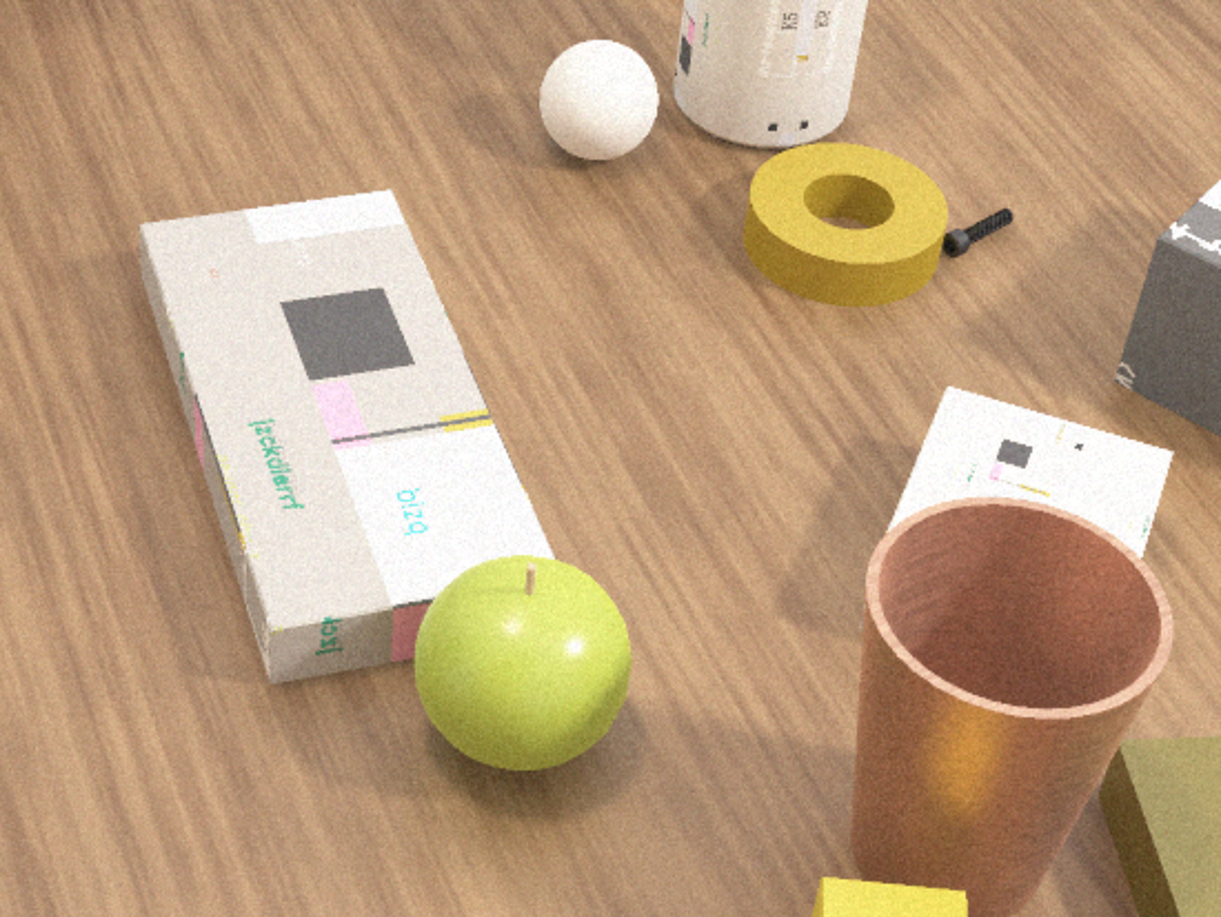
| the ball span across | 4.1 cm |
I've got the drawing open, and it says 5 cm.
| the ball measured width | 5 cm |
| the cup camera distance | 80.7 cm |
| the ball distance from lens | 105.8 cm |
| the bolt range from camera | 106 cm |
